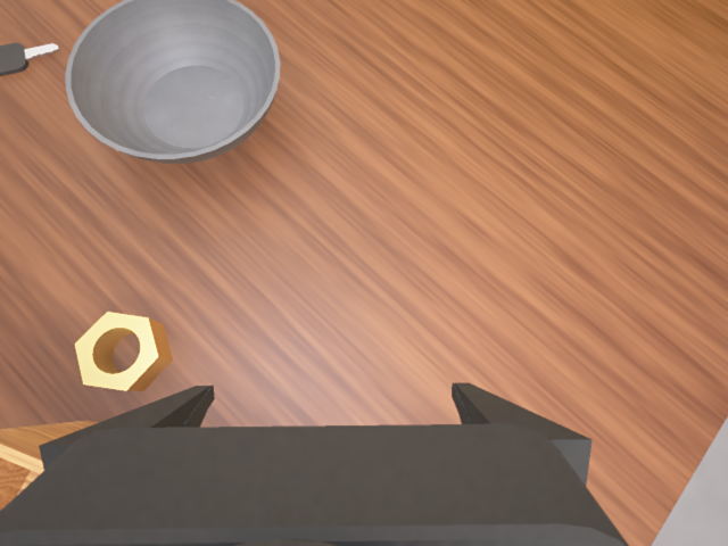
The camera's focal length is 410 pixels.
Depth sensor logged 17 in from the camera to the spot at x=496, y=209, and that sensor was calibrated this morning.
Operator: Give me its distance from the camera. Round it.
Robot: Based on your figure, 17 in.
